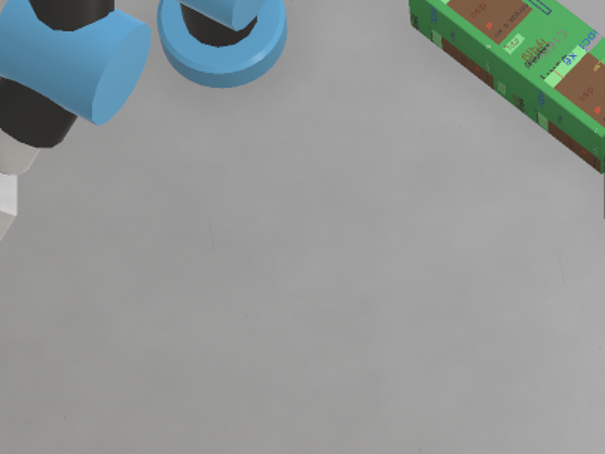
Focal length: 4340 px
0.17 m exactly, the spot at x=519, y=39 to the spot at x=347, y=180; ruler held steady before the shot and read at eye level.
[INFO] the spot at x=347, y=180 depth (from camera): 3.28 m
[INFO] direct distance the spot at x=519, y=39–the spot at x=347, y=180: 0.17 m
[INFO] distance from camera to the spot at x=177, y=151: 3.3 m
